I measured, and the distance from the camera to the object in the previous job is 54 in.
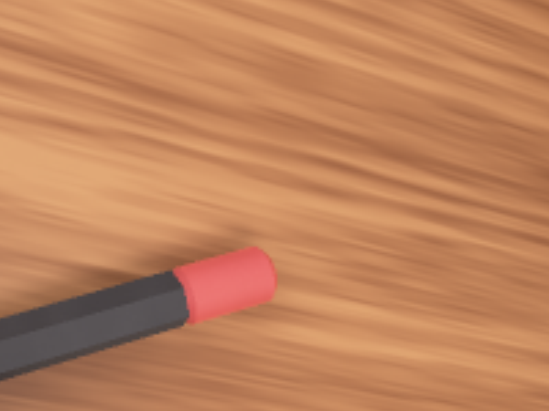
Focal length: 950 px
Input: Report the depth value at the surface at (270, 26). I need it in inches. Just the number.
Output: 5.6
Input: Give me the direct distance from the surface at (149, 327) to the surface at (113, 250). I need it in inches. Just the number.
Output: 0.5
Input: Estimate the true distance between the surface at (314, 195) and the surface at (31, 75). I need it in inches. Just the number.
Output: 1.8
